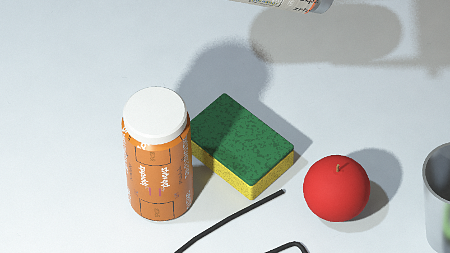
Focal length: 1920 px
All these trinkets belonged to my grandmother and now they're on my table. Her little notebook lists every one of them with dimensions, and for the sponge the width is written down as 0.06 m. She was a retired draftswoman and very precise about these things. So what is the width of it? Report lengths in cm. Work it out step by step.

Actual size = 6.0 cm (as stated)
No estimate is needed, so the answer is 6.0 cm.
